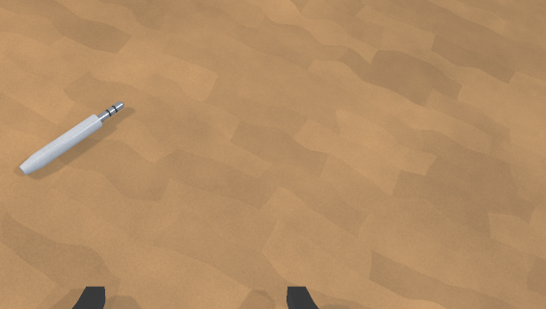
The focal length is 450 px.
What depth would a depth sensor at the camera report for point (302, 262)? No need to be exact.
Approximately 19 centimetres
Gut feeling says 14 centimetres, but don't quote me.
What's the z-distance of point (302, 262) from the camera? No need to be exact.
Approximately 19 centimetres
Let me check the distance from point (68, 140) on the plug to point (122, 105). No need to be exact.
Approximately 3 centimetres
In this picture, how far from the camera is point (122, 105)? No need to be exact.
Approximately 20 centimetres
